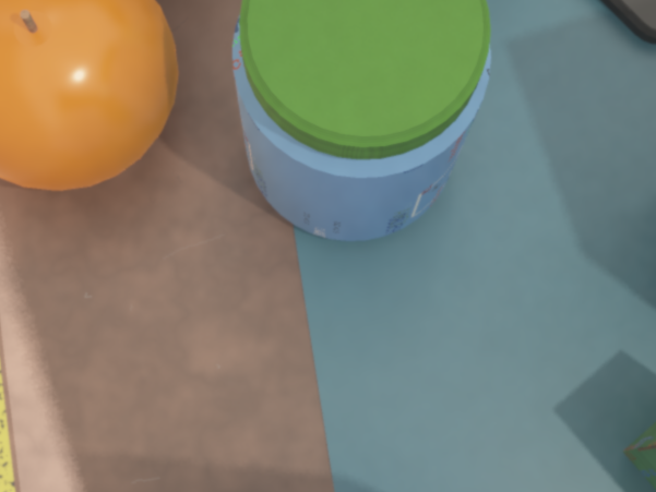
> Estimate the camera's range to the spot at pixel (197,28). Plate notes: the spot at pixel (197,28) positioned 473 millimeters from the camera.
473 millimeters
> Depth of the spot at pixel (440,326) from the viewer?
around 451 millimeters
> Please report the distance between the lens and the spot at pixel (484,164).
around 463 millimeters
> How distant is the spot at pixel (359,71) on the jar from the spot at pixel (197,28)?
around 143 millimeters
